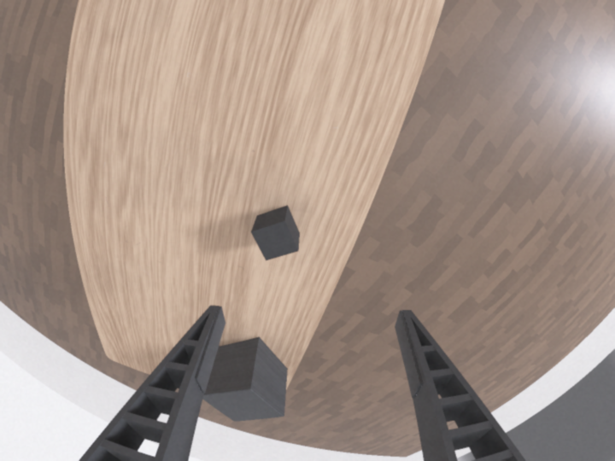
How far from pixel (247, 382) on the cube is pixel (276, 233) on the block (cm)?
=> approximately 13.1 centimeters
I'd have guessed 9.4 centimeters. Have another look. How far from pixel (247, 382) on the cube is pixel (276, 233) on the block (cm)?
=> approximately 13.1 centimeters
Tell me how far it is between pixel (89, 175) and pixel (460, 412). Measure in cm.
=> approximately 26.4 centimeters
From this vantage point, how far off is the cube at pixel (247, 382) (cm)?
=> approximately 21.3 centimeters
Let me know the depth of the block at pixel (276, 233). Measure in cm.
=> approximately 17.4 centimeters
